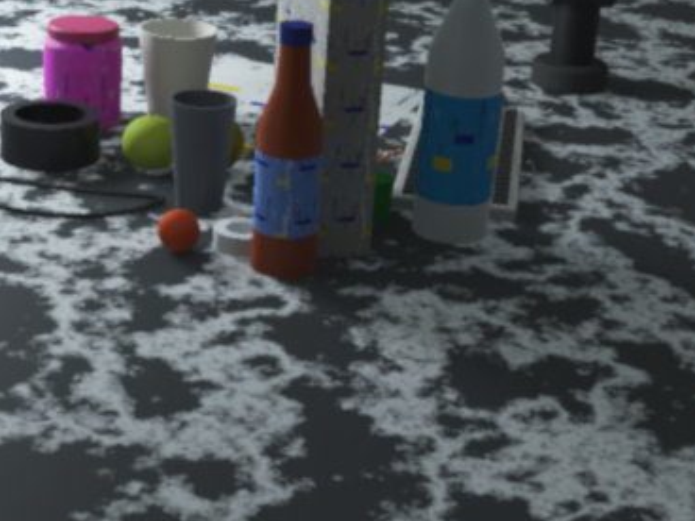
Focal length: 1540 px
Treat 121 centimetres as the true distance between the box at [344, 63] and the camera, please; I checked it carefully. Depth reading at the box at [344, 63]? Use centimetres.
121 centimetres

